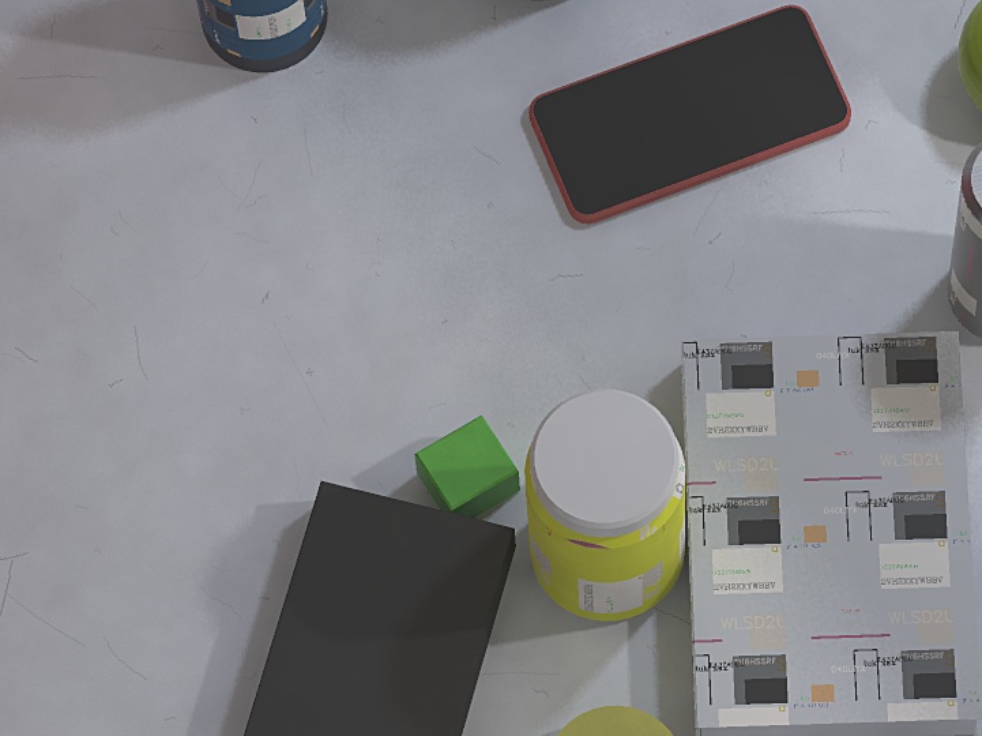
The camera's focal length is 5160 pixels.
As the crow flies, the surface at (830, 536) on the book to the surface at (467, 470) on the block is 0.17 m.
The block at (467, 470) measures 0.04 m across.
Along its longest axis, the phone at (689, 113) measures 0.14 m.
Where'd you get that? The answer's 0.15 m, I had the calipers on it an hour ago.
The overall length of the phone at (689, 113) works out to 0.15 m.
